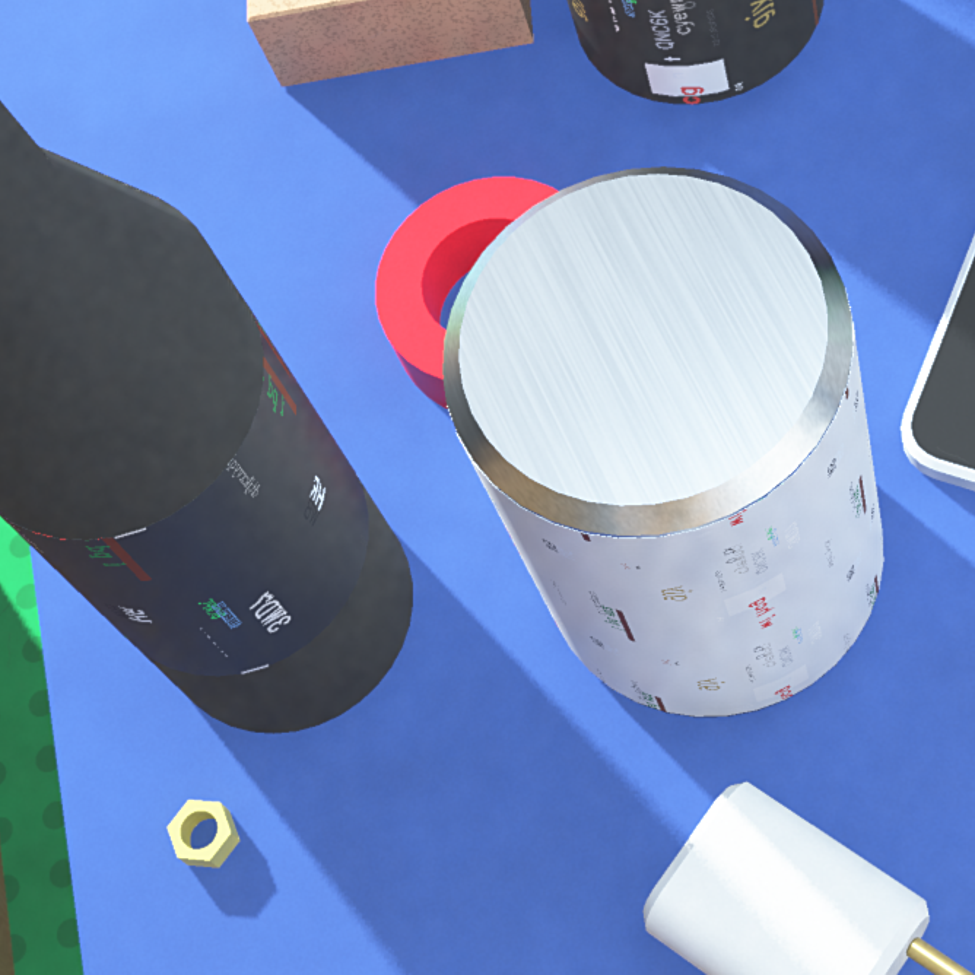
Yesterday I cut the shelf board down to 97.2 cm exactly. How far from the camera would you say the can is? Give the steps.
True size ~ 7.0 cm
Edge pixels: (478, 471), (865, 416)
Size in the image = sqrt((865 - 478)**2 + (471 - 416)**2) = 391 px
Focal length ~ 2240 px
Depth = focal length * true size / size in the image = 2240 * 7.0 / 391 = 40.1 cm
